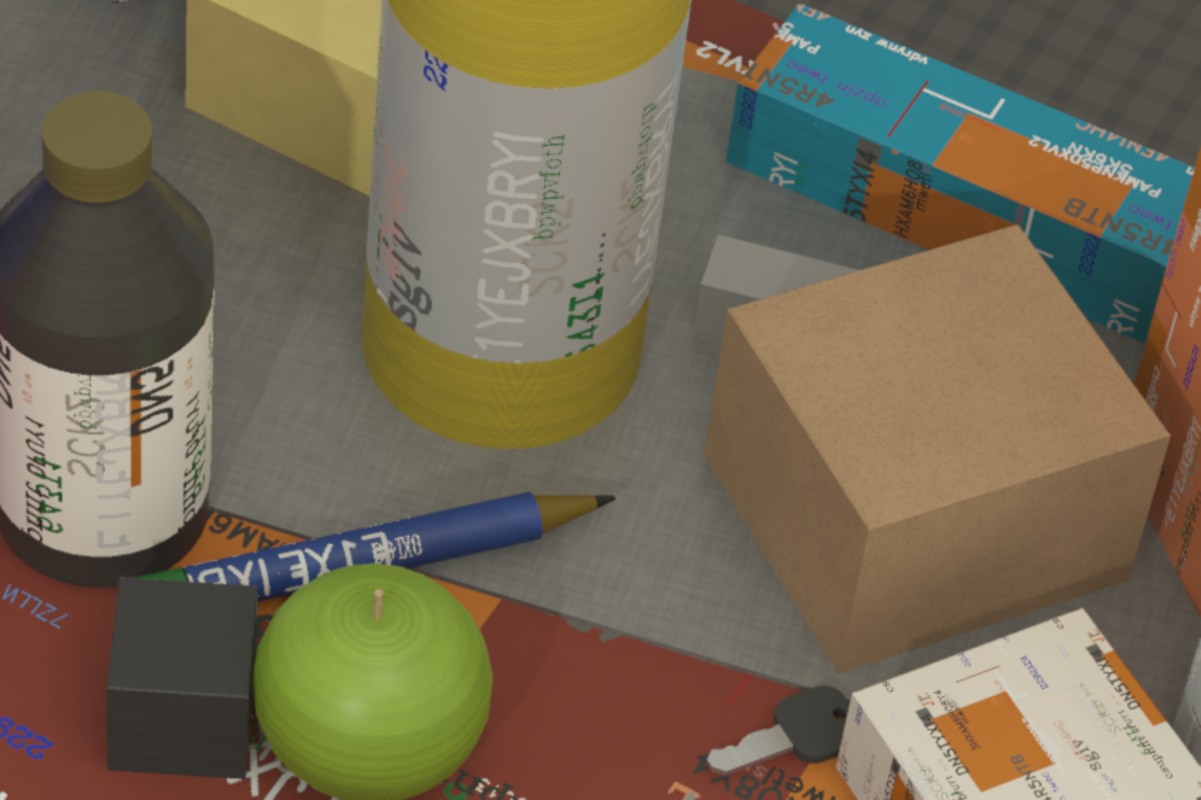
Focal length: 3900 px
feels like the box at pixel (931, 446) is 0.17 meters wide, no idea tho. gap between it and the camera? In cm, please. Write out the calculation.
Real span: about 12.3 cm
Opposite edges: (735, 507), (1129, 379)
Apparent span = sqrt((1129 - 735)^2 + (507 - 379)^2) = 414 px
Distance from the camera = focal length * real span / apparent span = 3900 * 12.3 / 414 = 115.9 cm
